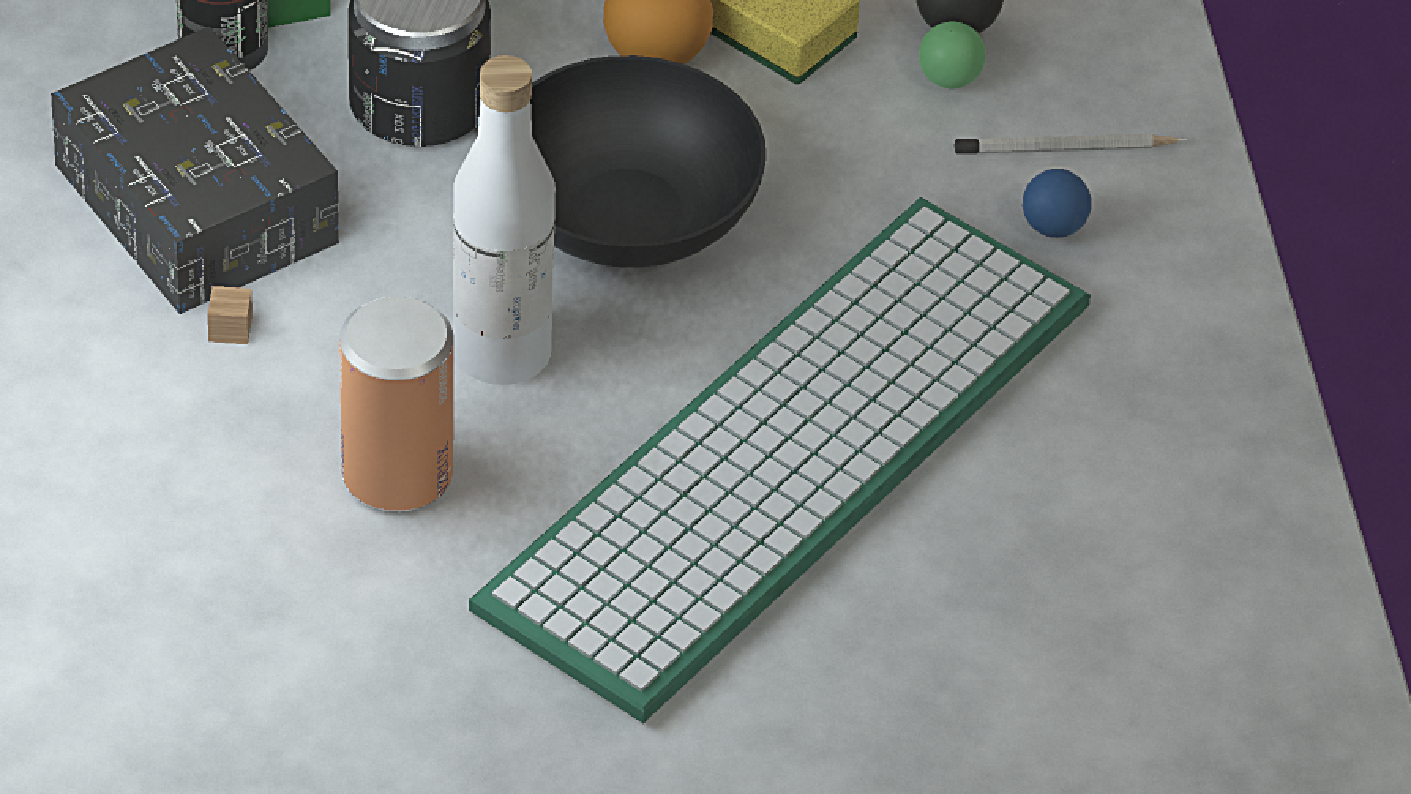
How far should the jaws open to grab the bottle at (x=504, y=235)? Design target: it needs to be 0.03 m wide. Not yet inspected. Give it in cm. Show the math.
Depth ≈ 322.7 cm
Edge pixels: (453, 220), (553, 220)
Size in pixels = 553 − 453 = 100 px
Focal length ≈ 5480 px
Real size = depth × size in pixels ÷ focal length = 322.7 × 100 ÷ 5480 = 5.9 cm
